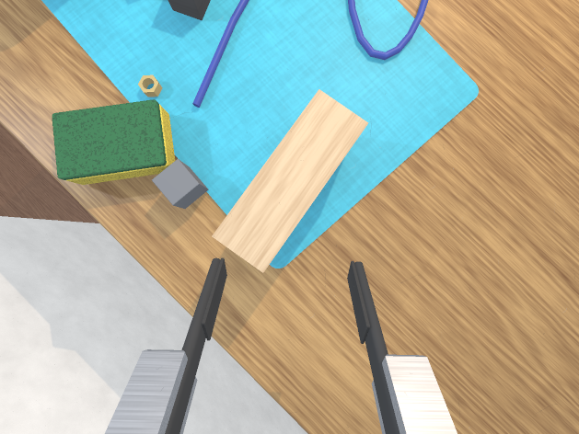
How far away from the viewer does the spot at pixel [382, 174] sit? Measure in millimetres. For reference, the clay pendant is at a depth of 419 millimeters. 247 millimeters
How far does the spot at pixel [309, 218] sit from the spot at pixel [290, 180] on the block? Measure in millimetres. 71 millimeters
